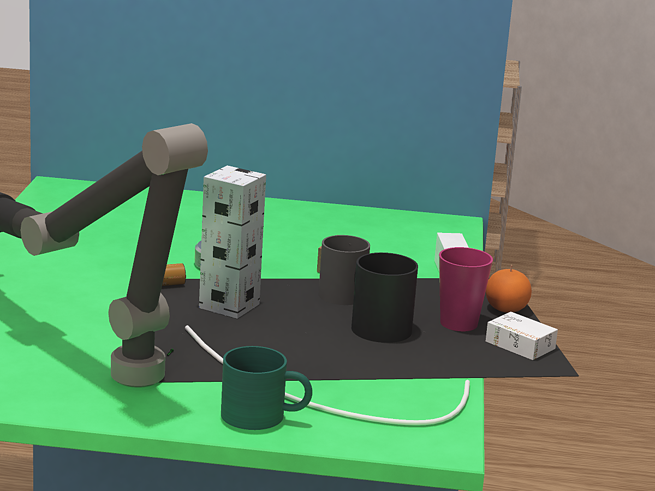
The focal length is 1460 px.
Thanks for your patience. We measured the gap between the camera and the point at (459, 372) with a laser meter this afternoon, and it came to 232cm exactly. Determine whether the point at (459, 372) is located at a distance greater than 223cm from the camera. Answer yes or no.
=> Yes.
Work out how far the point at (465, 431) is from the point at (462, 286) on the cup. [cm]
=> A string stretched from the point at (462, 286) on the cup to the point at (465, 431) would measure 36cm.
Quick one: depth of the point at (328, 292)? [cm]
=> The camera is separated from the point at (328, 292) by 255cm.
